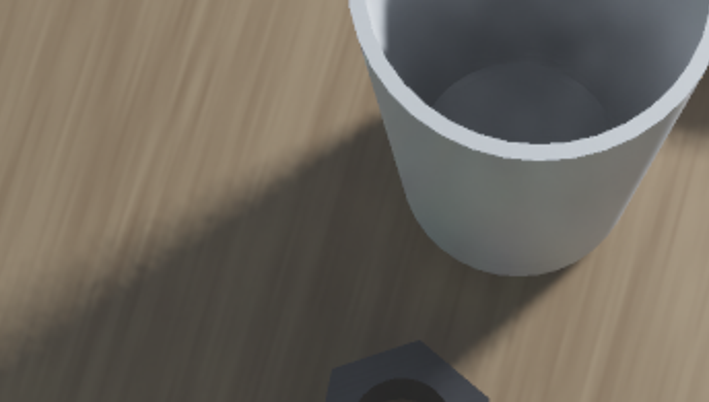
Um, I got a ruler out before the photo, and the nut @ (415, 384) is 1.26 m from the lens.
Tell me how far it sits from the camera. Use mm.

1260 millimeters

